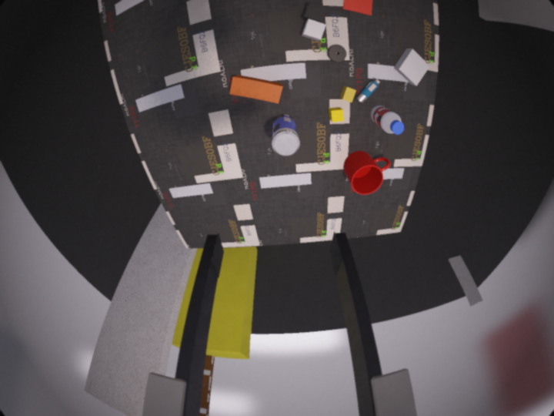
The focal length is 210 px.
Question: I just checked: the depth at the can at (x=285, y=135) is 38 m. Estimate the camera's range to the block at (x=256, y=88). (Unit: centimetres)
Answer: I'd estimate 38.7 cm.

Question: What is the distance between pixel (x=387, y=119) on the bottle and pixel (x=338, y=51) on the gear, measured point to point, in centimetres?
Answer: My estimate is 18.6 cm.

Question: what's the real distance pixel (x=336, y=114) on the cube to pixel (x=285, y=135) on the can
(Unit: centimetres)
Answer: They're about 16.3 cm apart.

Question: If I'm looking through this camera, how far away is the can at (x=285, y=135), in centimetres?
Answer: That 38 m doesn't fit this picture. I'd estimate 38 cm.

